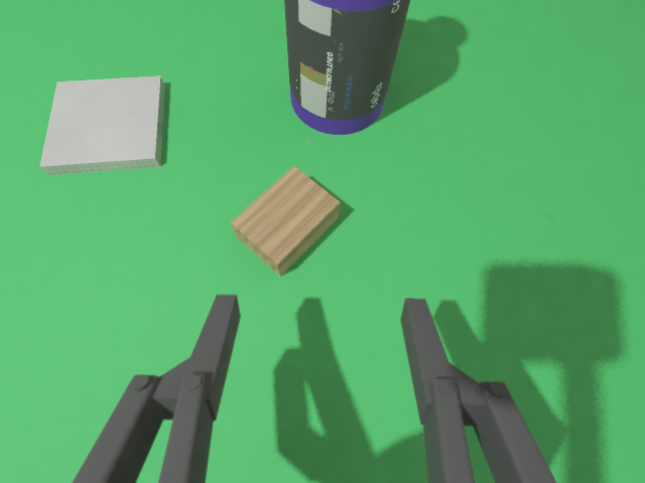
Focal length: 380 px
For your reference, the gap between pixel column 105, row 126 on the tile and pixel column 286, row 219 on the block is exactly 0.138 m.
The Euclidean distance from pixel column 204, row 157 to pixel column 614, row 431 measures 0.273 m.
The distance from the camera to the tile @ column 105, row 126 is 0.239 m.
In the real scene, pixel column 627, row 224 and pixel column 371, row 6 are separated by 0.203 m, point to point.
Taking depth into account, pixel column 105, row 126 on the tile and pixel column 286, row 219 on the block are 0.138 m apart.
